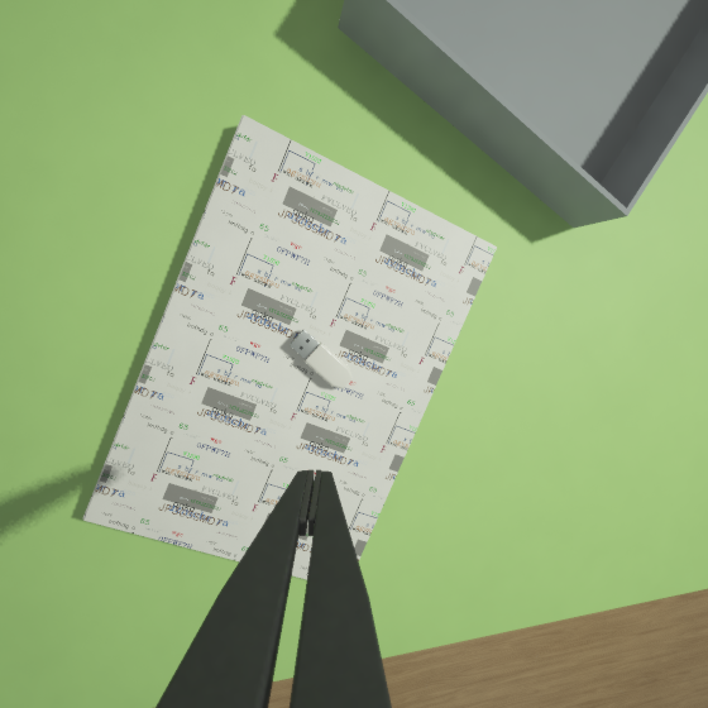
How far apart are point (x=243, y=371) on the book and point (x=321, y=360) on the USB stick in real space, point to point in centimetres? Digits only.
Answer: 4.5
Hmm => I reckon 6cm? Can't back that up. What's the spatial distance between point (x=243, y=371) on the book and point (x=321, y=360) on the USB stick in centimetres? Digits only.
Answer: 4.5
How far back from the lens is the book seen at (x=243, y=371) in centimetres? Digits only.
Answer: 23.1
